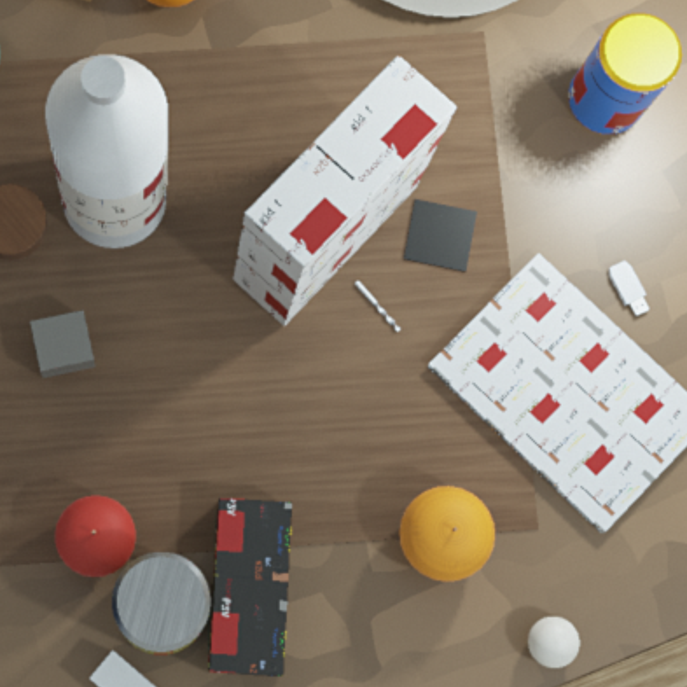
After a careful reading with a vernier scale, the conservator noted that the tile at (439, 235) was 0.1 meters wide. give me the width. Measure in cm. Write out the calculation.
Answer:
Real size ~ 10.0 cm (from the question)
Answer: 10.0 cm
